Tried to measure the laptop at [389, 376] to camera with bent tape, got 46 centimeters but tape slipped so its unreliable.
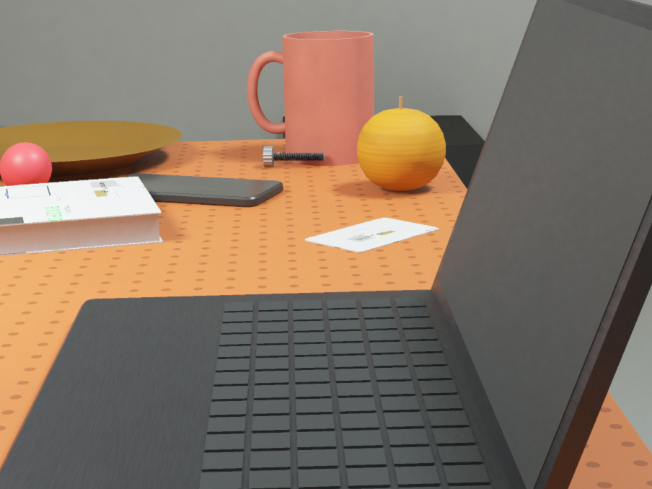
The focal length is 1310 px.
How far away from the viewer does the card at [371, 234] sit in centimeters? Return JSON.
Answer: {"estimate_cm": 93.1}
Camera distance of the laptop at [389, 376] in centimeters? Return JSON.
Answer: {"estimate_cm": 61.7}
